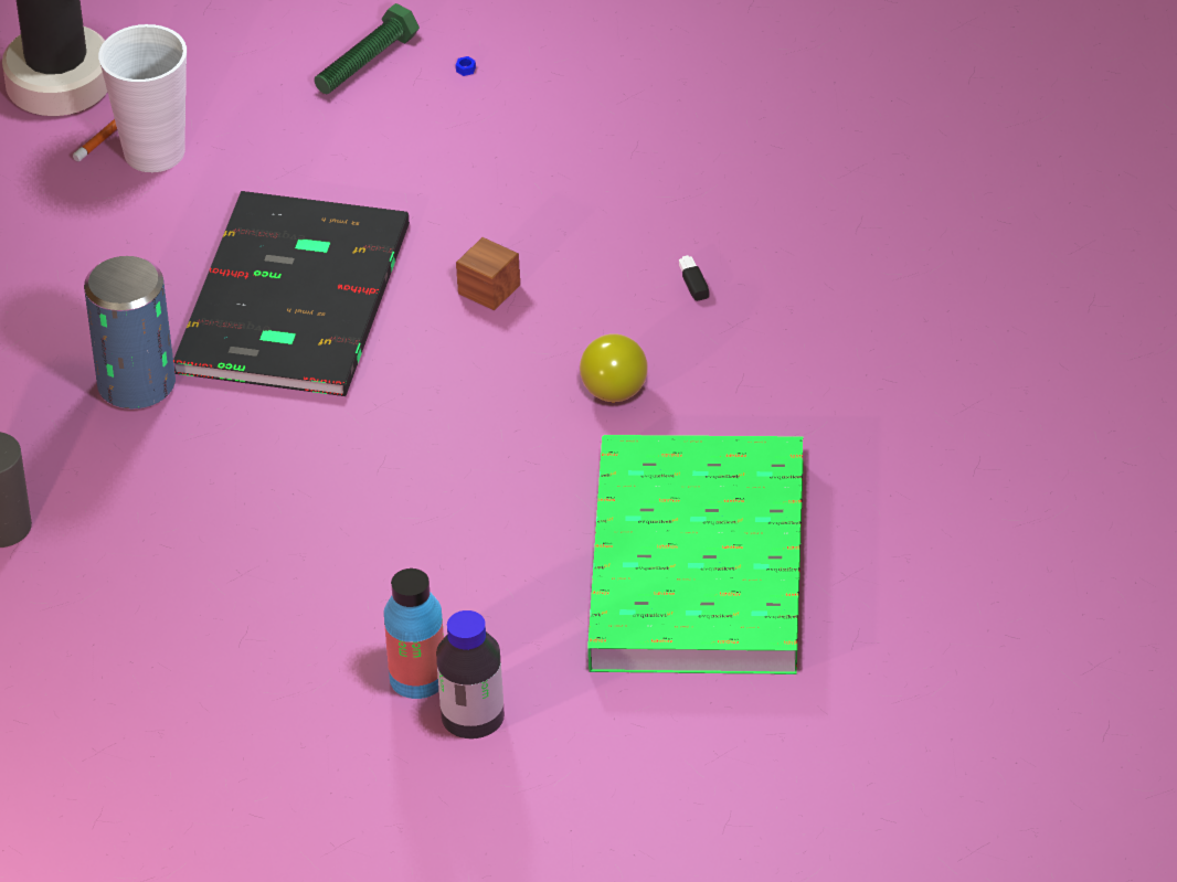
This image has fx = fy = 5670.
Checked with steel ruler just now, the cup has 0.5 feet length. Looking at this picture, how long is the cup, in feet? Using the given value, 0.5 feet.
